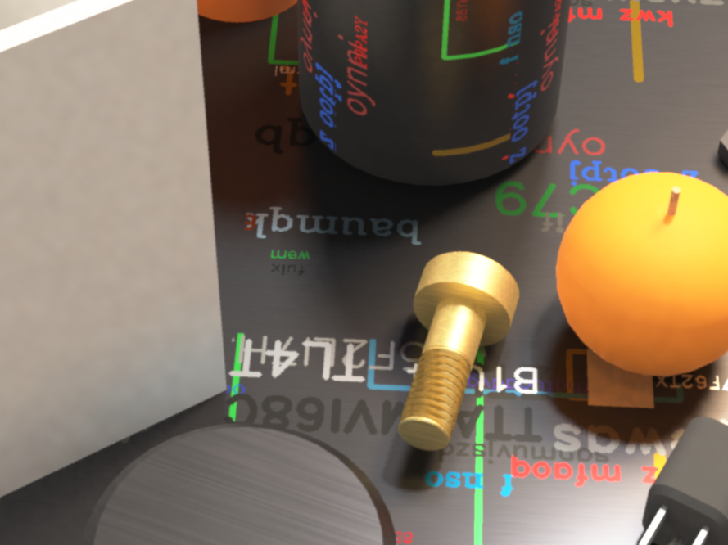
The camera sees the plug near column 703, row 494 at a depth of 544 millimeters.
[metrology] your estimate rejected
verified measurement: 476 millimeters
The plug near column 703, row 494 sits 476 millimeters from the camera.
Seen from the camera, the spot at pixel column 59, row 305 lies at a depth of 462 millimeters.
